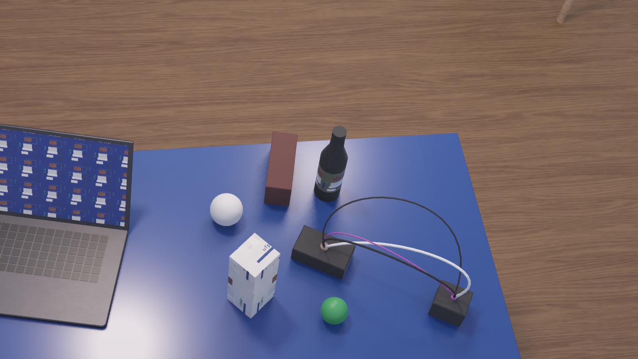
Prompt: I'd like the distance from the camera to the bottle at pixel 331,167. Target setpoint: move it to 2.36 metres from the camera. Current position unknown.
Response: 1.93 metres

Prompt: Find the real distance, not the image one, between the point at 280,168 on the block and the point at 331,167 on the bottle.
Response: 0.13 metres

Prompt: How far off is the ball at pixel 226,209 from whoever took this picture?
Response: 1.92 metres

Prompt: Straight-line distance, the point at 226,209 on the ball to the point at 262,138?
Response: 1.08 metres

